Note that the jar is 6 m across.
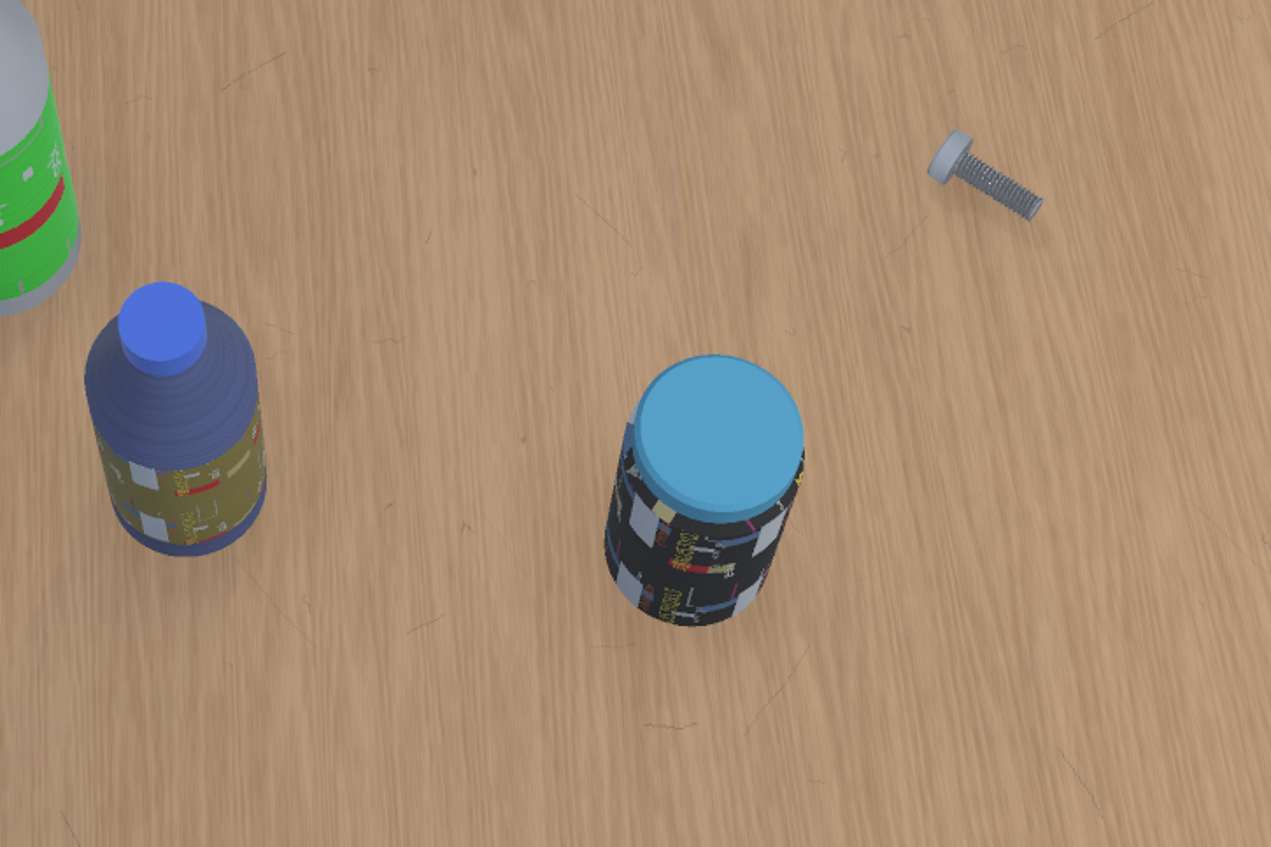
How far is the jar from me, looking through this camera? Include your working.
6 m can't be right, so I'll go by the picture.
True size ≈ 6.1 cm
Endpoints: (617, 469), (787, 511)
Apparent size = sqrt((787 - 617)^2 + (511 - 469)^2) = 175 px
Focal length ≈ 2820 px
Distance = focal length * true size / apparent size = 2820 * 6.1 / 175 = 98.3 cm
